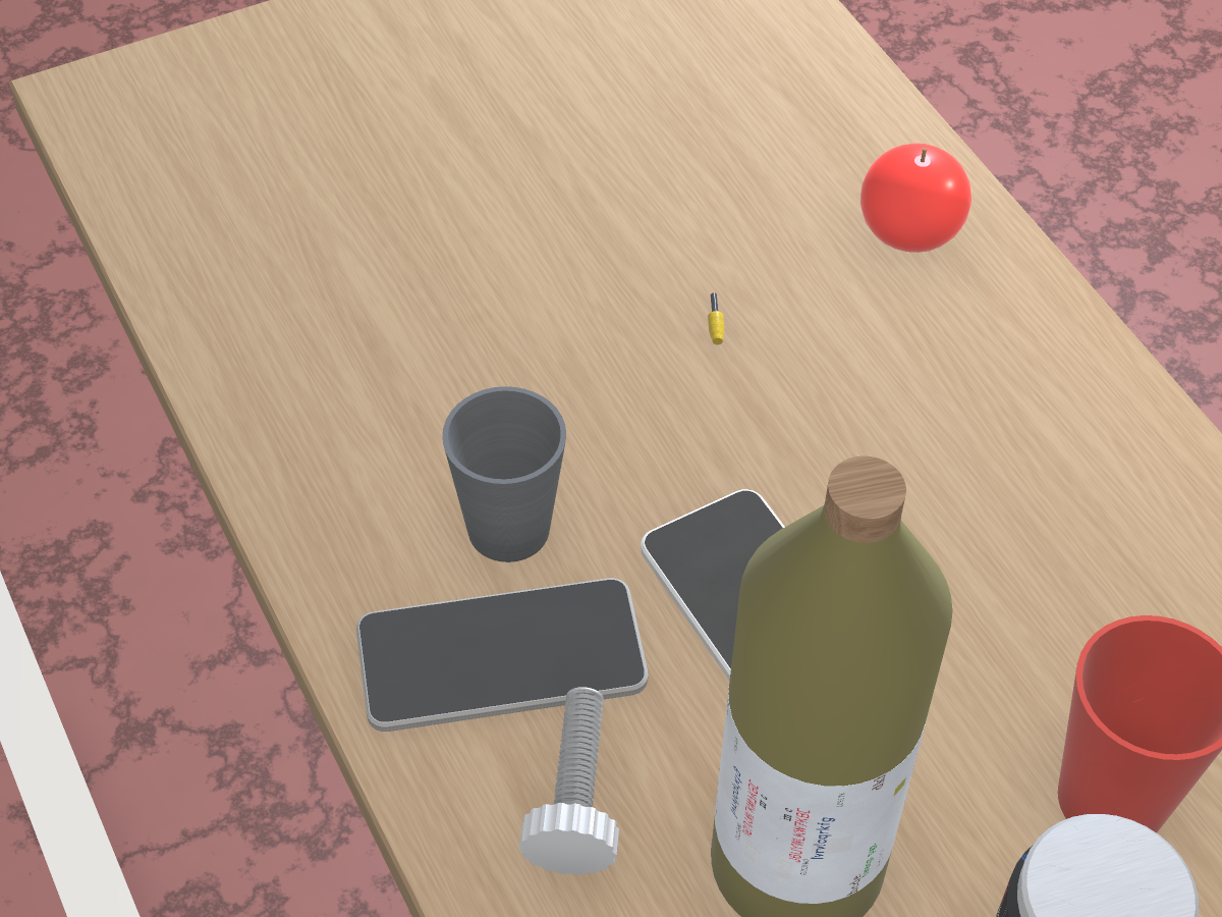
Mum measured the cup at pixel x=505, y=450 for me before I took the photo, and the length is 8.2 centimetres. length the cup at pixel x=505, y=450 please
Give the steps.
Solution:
Physical size ≈ 8.2 cm (given)
No estimate is needed, so the answer is 8.2 cm.
